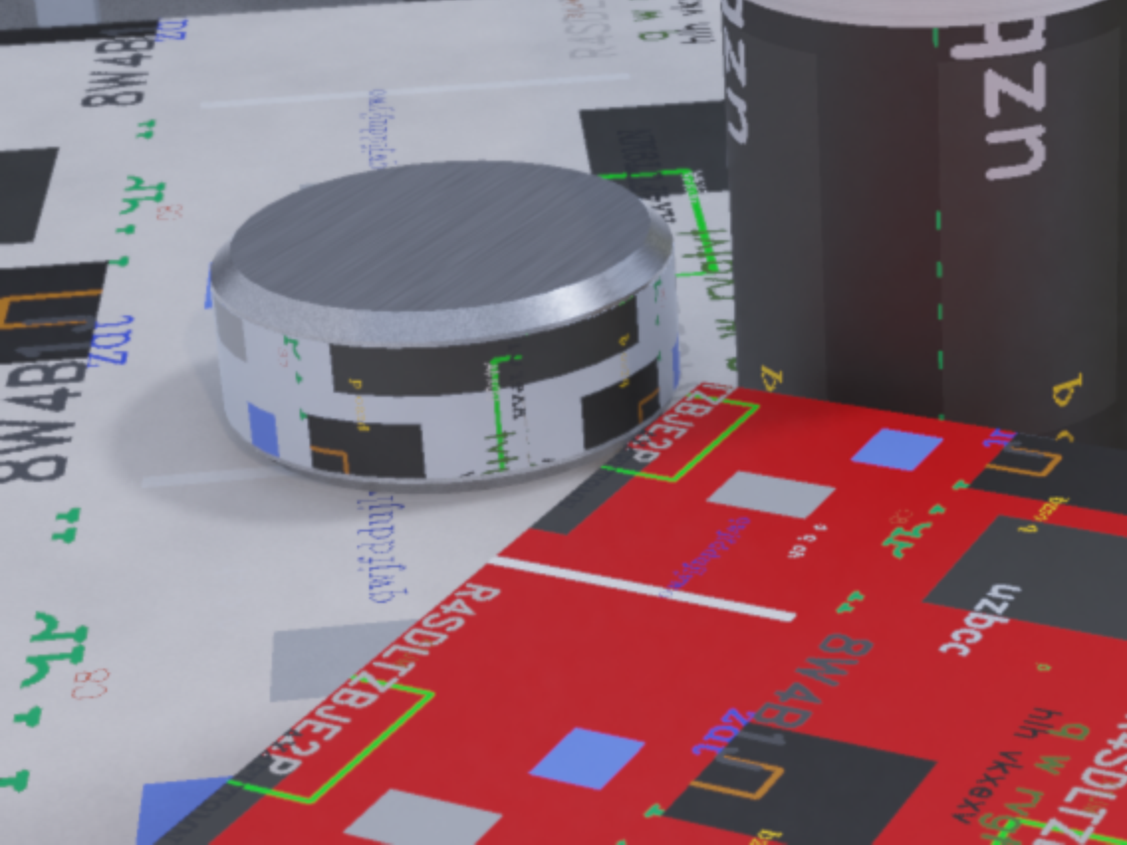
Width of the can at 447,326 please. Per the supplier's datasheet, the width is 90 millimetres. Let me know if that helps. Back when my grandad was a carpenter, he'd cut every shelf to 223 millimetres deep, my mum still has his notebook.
90 millimetres
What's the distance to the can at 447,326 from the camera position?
576 millimetres
